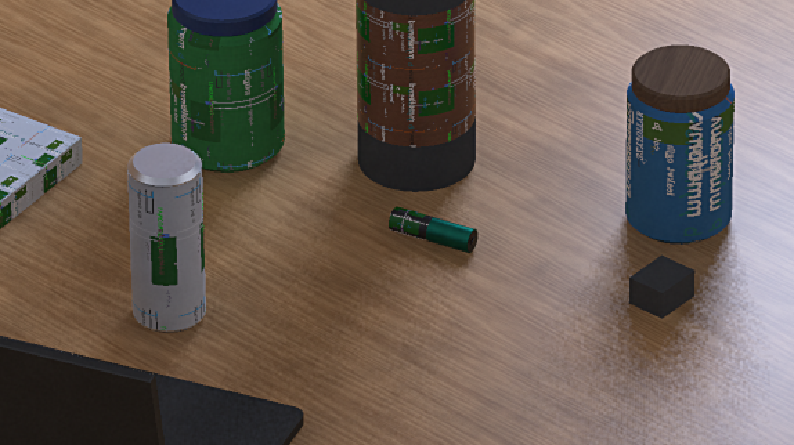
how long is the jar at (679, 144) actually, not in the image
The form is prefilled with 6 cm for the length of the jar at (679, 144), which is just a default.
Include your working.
Depth ~ 494.5 cm
Edge pixels: (678, 244), (681, 45)
Size in pixels = sqrt((681 - 678)**2 + (244 - 45)**2) = 199 px
Focal length ~ 6790 px
Physical size = depth * size in pixels / focal length = 494.5 * 199 / 6790 = 14.5 cm
